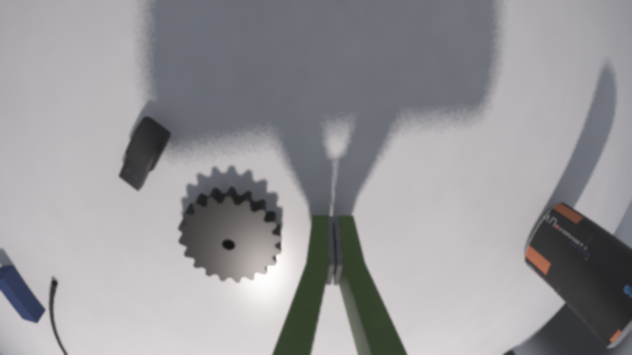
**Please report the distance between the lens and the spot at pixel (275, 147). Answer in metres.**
0.1 m

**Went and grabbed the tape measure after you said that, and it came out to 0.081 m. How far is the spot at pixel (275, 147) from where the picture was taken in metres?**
0.081 m

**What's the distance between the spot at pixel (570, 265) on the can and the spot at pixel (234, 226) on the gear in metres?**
0.177 m

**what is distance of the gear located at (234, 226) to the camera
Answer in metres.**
0.081 m

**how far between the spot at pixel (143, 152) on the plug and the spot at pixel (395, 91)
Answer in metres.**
0.085 m

